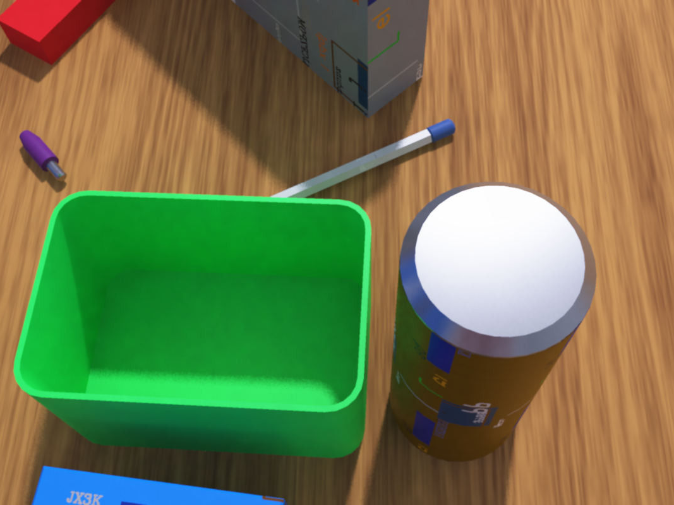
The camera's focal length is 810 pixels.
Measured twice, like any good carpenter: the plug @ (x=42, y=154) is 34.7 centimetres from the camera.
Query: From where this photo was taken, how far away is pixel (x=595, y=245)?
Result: approx. 32.7 centimetres
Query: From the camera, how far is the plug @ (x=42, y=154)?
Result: 34.7 centimetres
